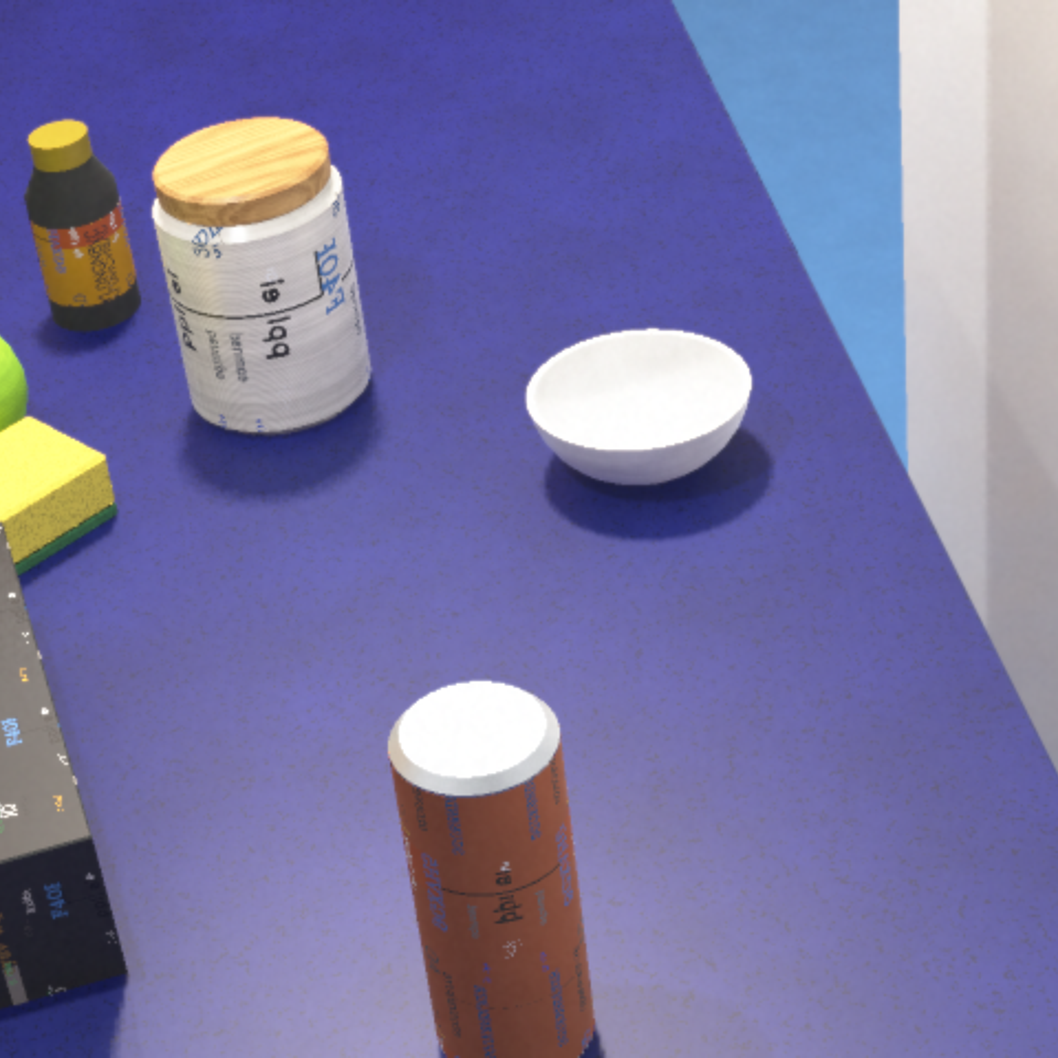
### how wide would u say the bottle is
4.5 centimeters.

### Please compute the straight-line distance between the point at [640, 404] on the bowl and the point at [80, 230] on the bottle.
30.1 centimeters.

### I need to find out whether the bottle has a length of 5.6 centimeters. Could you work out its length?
10.7 centimeters.

